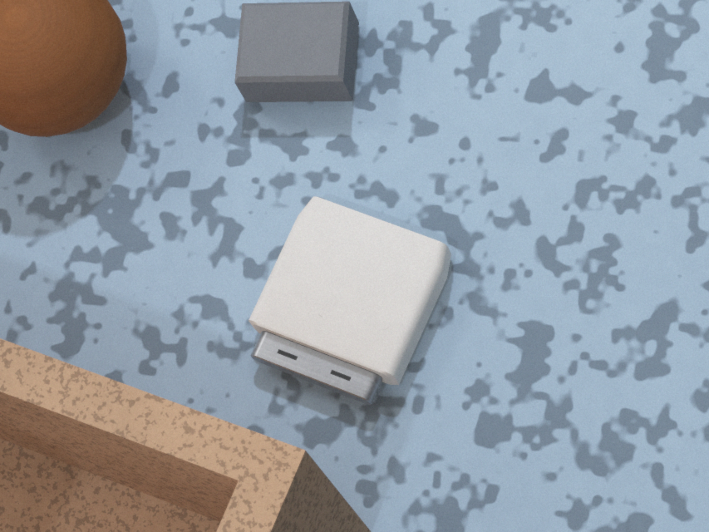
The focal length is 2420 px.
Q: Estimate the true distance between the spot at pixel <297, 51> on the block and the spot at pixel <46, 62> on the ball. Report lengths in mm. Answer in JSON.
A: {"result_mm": 63}
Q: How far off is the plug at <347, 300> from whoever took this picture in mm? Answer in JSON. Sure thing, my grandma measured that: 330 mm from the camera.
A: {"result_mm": 330}
